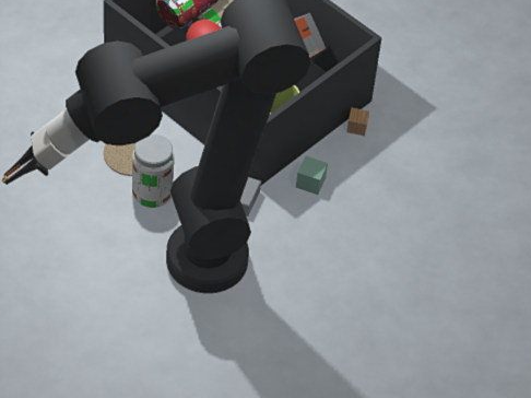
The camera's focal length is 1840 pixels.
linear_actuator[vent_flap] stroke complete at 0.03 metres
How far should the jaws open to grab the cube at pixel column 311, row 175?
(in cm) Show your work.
Depth ≈ 320.4 cm
Opposite edges: (299, 171), (325, 179)
Apparent span = √((325 - 299)² + (179 - 171)²) = 27 px
Real span = depth · apparent span / focal length = 320.4 · 27 / 1840 = 4.7 cm
